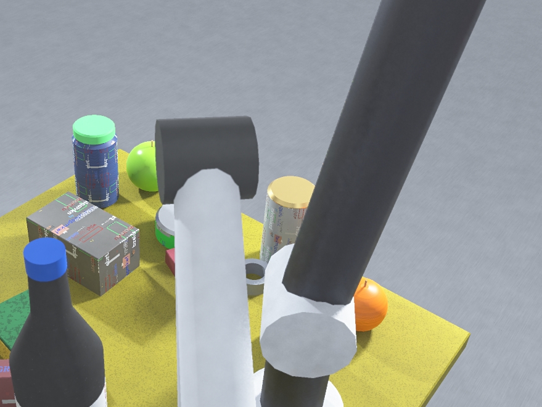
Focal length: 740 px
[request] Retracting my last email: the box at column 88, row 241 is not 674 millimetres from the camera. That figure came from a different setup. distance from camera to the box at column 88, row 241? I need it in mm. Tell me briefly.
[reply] Maybe 911 millimetres.
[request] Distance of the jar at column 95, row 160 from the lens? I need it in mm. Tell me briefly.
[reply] Depth: 1004 millimetres.
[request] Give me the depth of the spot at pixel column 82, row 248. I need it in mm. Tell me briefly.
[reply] The depth is 900 millimetres.
